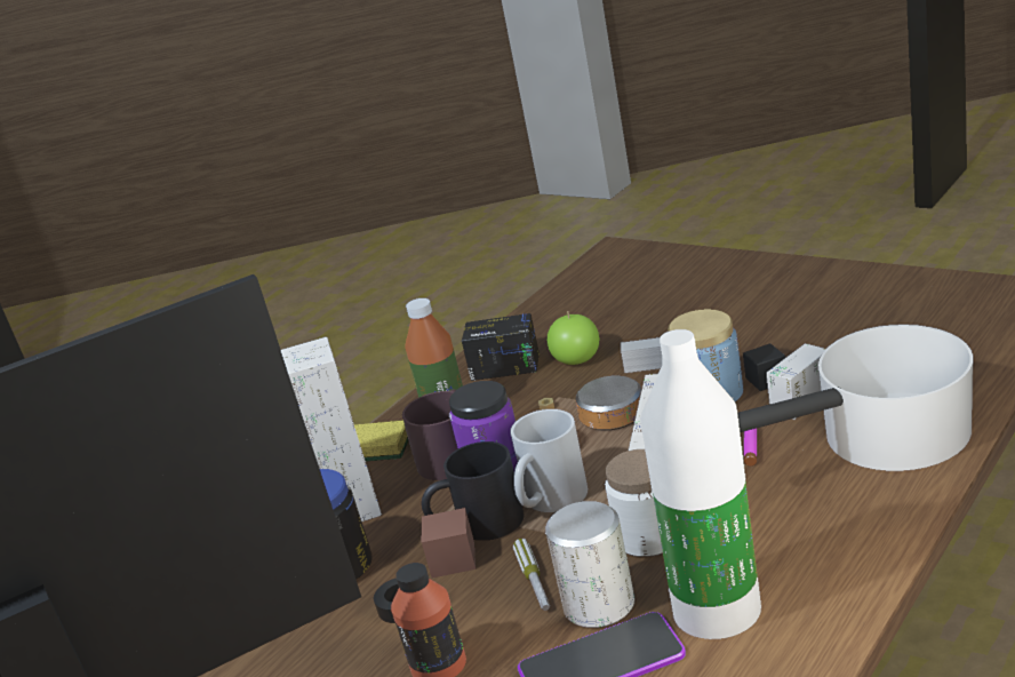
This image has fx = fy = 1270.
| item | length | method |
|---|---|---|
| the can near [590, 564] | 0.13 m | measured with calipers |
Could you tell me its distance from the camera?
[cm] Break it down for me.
True span ≈ 13.0 cm (your figure)
Edge pixels: (578, 502), (602, 625)
Span in pixels = √((602 - 578)² + (625 - 502)²) = 125 px
Depth = focal length × true span / span in pixels = 1270 × 13.0 / 125 = 132.1 cm
